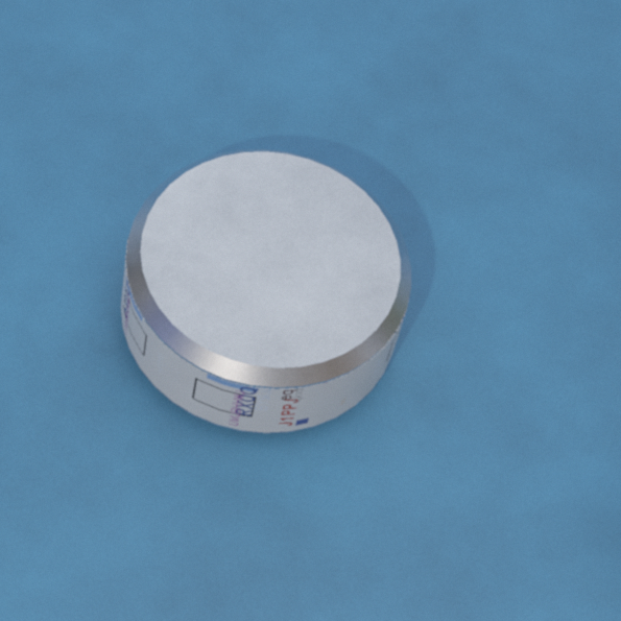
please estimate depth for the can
567 mm
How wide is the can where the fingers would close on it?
83 mm
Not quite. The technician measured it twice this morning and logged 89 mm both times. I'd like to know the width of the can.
89 mm
